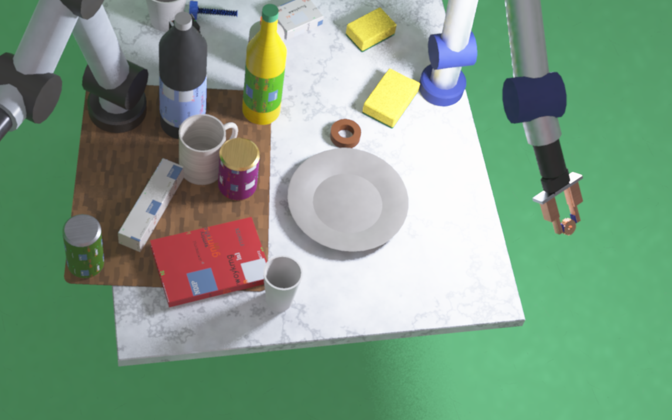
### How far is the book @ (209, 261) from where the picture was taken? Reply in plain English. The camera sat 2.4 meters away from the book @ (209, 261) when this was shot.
Seen from the camera, the book @ (209, 261) lies at a depth of 2.4 meters.

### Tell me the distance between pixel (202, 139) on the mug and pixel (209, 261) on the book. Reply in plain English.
Going straight from pixel (202, 139) on the mug to pixel (209, 261) on the book covers 0.27 meters.

